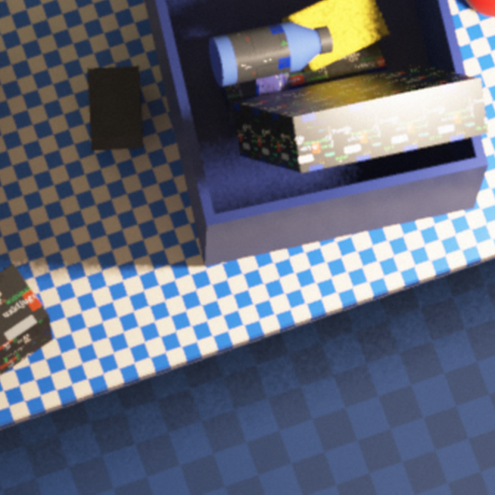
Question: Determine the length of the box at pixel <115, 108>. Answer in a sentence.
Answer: I'd say 9 cm.

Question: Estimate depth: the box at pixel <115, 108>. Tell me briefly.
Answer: Estimated at 473 cm.

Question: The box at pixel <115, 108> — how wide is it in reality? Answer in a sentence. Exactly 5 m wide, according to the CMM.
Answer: It looks closer to 5 cm, so I'd double-check that 5 m.

